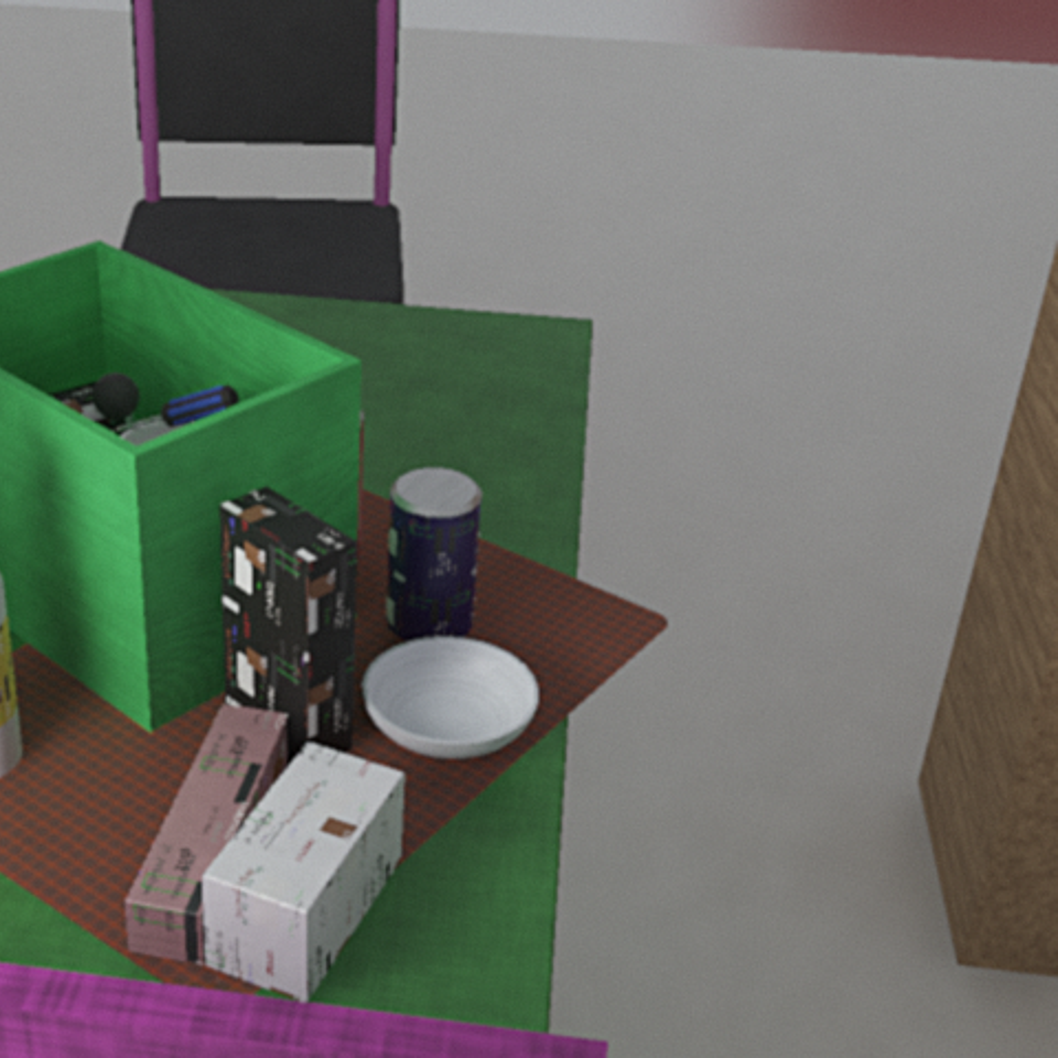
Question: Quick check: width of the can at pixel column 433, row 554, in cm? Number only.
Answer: 6

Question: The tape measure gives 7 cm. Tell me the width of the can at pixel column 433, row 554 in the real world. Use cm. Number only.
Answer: 7

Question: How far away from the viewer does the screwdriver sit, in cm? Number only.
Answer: 125

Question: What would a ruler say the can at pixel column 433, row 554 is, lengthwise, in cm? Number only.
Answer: 14

